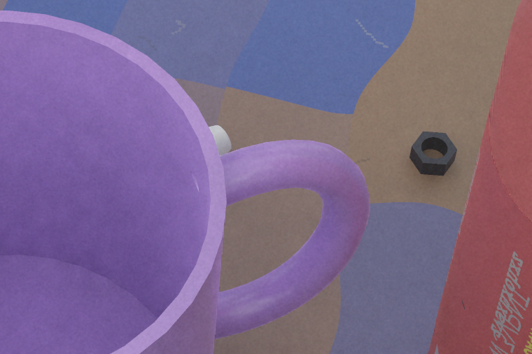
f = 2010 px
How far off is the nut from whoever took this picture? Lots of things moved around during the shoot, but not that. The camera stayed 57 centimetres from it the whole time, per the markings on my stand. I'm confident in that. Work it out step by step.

Depth = 57.0 cm, as given
Answer: 57.0 cm
